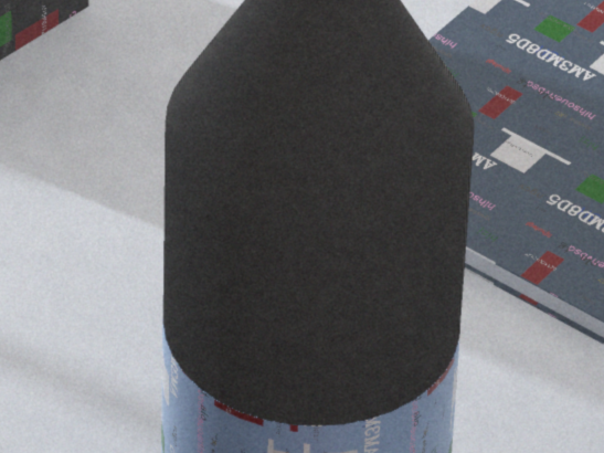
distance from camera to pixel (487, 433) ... 1.52 m
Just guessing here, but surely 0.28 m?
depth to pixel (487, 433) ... 1.52 m
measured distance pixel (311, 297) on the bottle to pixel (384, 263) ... 0.02 m
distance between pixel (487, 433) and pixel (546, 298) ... 0.07 m
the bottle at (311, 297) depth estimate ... 1.27 m
